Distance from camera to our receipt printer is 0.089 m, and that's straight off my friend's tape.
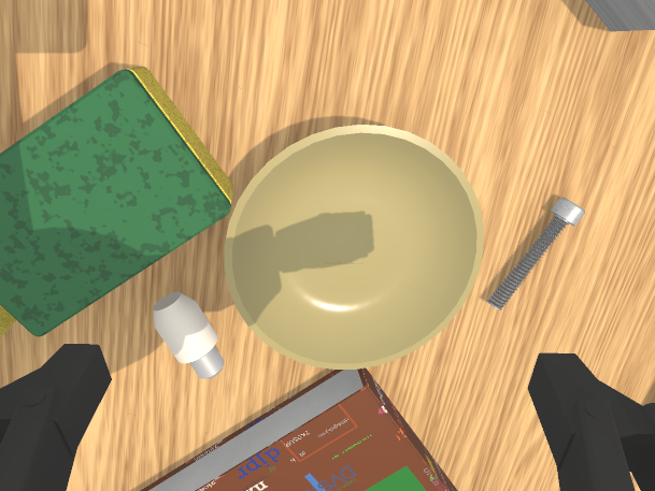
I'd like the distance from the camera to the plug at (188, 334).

Approx. 0.206 m

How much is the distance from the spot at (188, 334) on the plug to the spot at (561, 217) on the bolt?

Approx. 0.167 m

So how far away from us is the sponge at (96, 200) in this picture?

Approx. 0.167 m

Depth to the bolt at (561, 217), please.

Approx. 0.222 m

